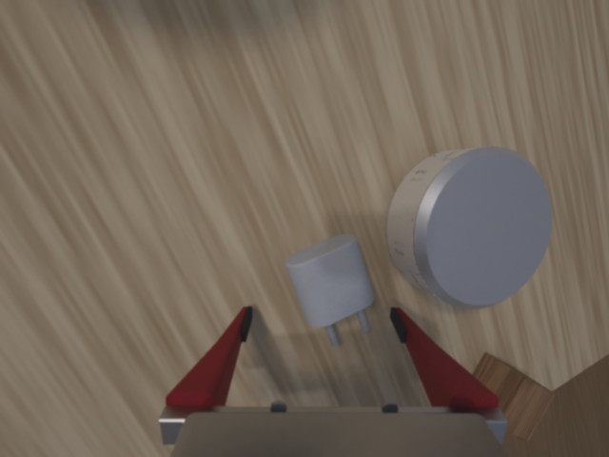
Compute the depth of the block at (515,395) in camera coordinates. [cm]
Roughly 19.3 centimetres
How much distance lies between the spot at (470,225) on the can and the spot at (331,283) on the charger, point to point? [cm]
Roughly 7.4 centimetres
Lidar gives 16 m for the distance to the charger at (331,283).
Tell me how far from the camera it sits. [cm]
Roughly 16 centimetres. The 16 m figure must have the wrong number or unit.
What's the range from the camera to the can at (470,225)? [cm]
Roughly 16 centimetres
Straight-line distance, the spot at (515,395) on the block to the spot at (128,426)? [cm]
Roughly 21.5 centimetres
